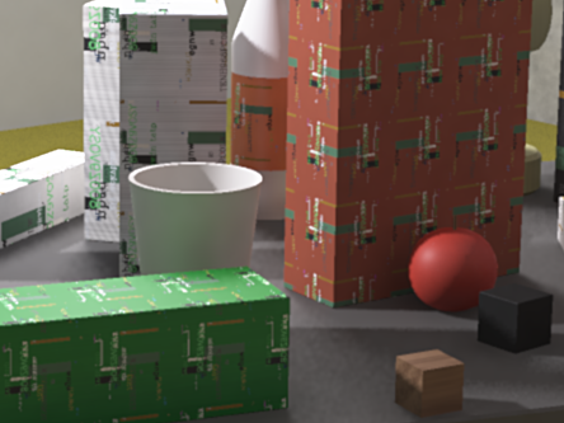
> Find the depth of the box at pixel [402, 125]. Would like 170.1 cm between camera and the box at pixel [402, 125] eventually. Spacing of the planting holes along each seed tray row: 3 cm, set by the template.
132.4 cm
